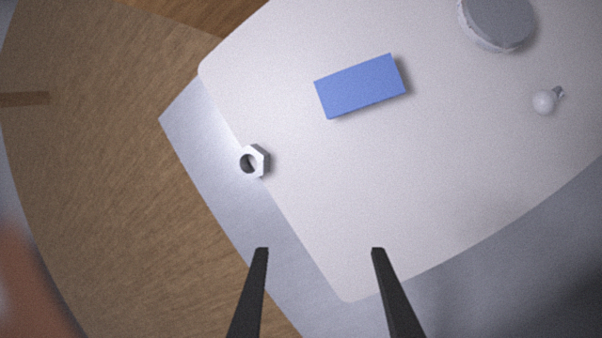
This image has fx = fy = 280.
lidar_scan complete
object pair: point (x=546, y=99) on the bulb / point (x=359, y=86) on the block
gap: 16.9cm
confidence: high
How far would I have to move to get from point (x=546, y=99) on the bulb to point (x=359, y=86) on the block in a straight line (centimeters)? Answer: 16.9 cm.
